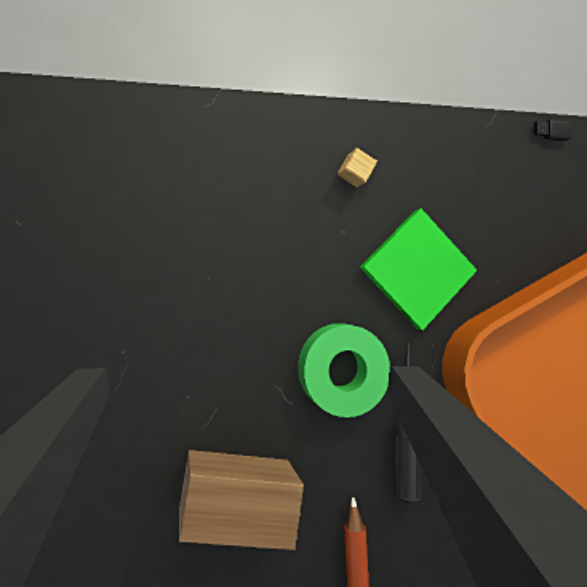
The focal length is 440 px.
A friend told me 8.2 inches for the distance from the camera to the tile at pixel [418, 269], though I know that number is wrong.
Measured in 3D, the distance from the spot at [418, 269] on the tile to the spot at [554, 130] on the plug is 7.6 inches.
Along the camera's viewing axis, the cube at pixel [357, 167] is 14.3 inches out.
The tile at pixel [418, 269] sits 15.3 inches from the camera.
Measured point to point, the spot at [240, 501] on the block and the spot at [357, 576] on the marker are 5 inches apart.
